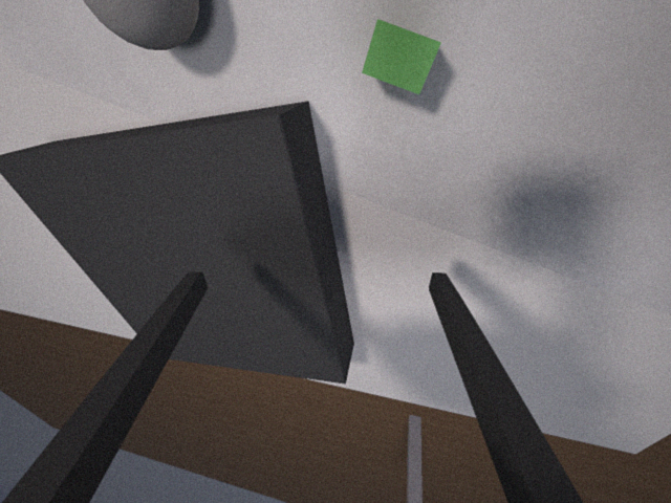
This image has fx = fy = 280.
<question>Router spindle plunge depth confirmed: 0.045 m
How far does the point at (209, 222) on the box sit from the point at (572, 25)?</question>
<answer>About 0.179 m.</answer>
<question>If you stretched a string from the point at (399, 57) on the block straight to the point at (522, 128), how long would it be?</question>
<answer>About 0.068 m.</answer>
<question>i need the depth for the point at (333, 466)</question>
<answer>About 2.243 m.</answer>
